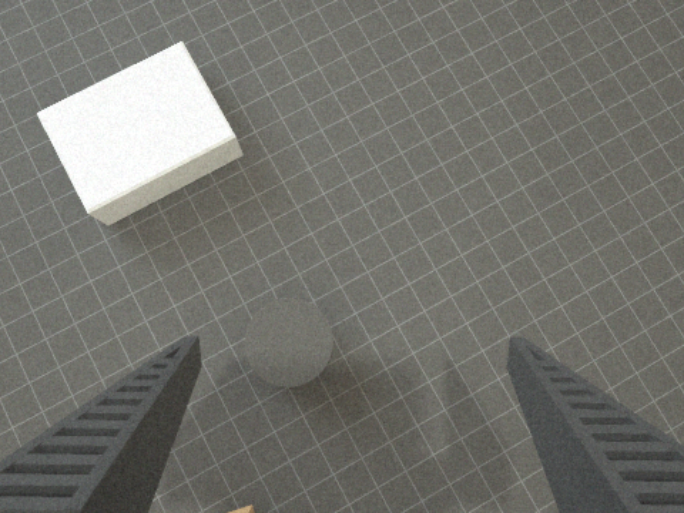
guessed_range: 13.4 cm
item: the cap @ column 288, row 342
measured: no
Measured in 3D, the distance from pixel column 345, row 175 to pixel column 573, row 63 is 14.3 cm.
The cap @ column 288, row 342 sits 27 cm from the camera.
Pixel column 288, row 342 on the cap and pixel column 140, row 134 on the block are 12.3 cm apart.
